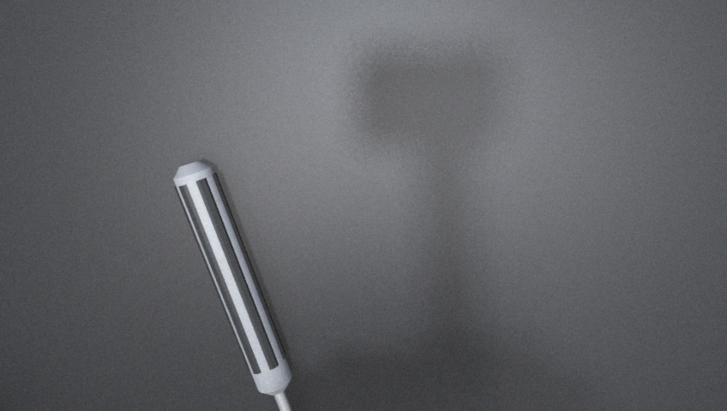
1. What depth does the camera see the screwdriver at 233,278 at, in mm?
161mm
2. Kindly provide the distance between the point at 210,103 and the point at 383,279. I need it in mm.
74mm
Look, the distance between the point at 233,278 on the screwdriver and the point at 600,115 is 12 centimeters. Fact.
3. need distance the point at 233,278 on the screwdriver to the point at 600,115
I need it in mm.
120mm
